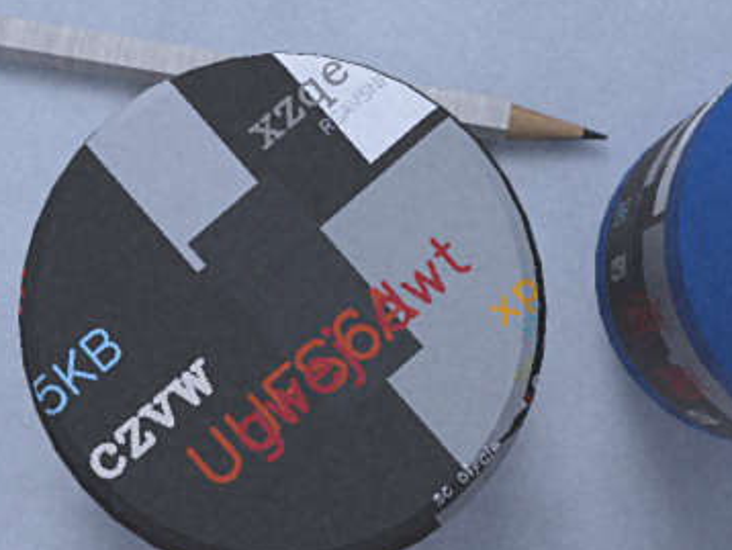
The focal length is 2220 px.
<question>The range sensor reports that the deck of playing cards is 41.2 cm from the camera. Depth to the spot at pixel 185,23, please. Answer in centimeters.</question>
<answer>The camera sees the spot at pixel 185,23 at a depth of 39.3 cm.</answer>
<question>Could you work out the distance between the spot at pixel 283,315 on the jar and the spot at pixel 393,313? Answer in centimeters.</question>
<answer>In the real scene, the spot at pixel 283,315 on the jar and the spot at pixel 393,313 are separated by 1.4 cm, point to point.</answer>
